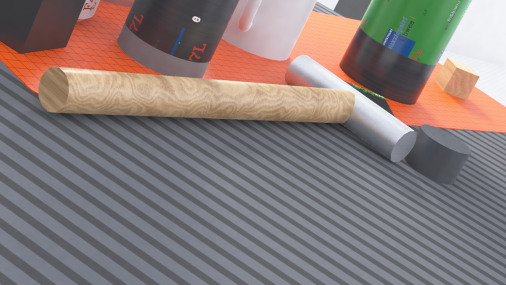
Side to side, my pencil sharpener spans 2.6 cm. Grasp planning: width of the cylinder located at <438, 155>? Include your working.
Distance ~ 78.1 cm
Endpoints: (415, 142), (462, 168)
Span in pixels = sqrt((462 - 415)**2 + (168 - 142)**2) = 54 px
Focal length ~ 1080 px
Real span = distance * span in pixels / focal length = 78.1 * 54 / 1080 = 3.9 cm
